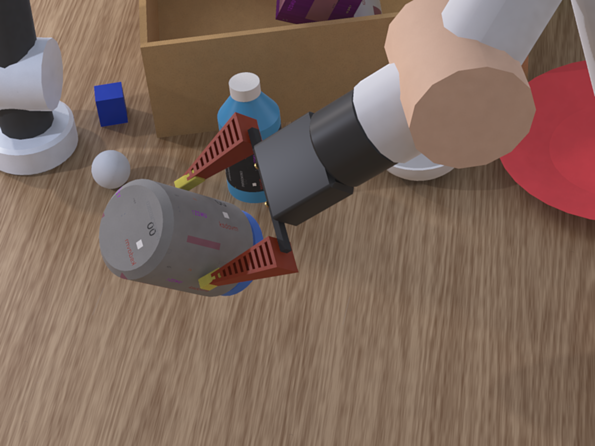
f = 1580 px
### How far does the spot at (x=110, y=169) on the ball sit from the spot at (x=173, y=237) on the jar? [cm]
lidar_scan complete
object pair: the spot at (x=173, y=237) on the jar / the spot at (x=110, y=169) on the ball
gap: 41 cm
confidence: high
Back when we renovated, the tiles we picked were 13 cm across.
41 cm

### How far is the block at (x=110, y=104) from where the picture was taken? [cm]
170 cm

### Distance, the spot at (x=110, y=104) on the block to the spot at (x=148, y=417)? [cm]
42 cm

